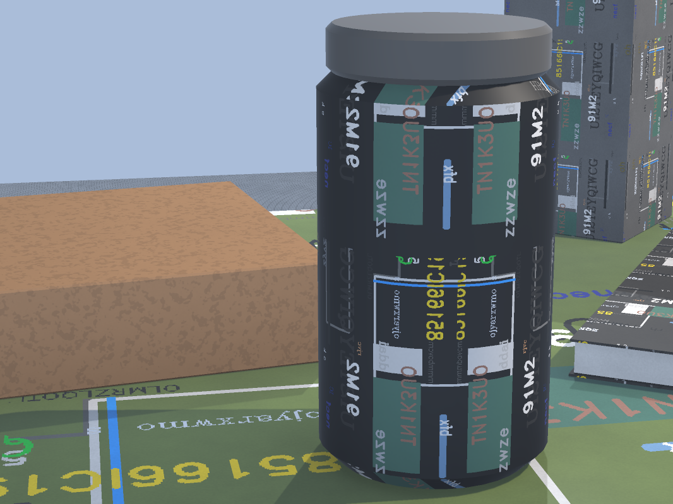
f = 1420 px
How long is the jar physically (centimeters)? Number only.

14.9

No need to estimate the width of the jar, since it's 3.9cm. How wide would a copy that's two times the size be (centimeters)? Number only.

7.8

